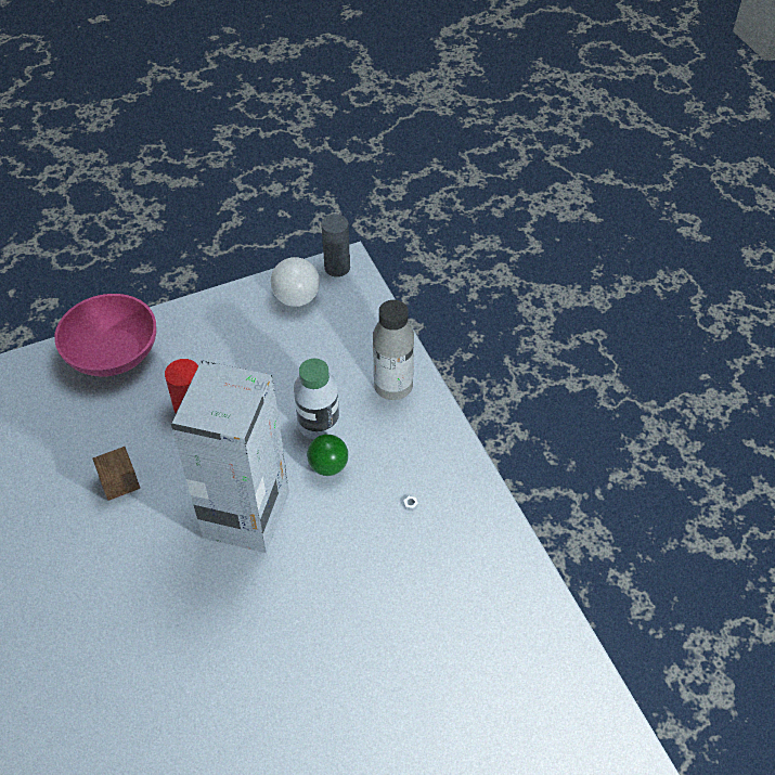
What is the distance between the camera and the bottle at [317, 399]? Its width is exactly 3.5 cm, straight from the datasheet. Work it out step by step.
True span = 3.5 cm (your figure)
Endpoints: (294, 400), (337, 395)
Span in pixels = √((337 − 294)² + (400 − 395)²) = 43 px
Focal length ≈ 1080 px
Distance = focal length × true span / span in pixels = 1080 × 3.5 / 43 = 87.9 cm
